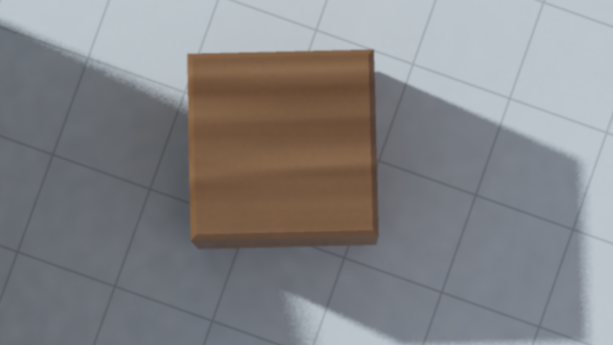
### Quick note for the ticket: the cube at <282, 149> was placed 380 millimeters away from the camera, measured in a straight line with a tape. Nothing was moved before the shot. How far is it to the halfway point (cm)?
19 centimeters

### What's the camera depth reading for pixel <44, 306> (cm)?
40.2 centimeters

